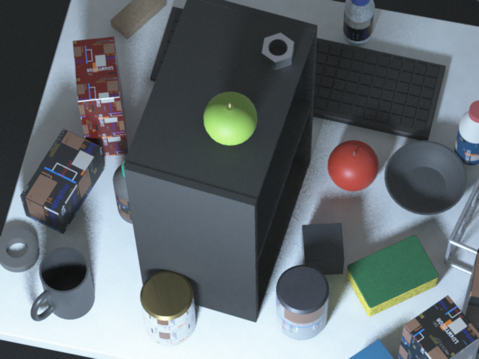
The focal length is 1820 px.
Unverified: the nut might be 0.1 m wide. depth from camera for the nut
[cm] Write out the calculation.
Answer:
Physical span ≈ 4.0 cm
Opposite edges: (262, 48), (293, 53)
Span in pixels = √((293 - 262)² + (53 - 48)²) = 31 px
Distance from the camera = focal length × physical span / span in pixels = 1820 × 4.0 / 31 = 234.8 cm
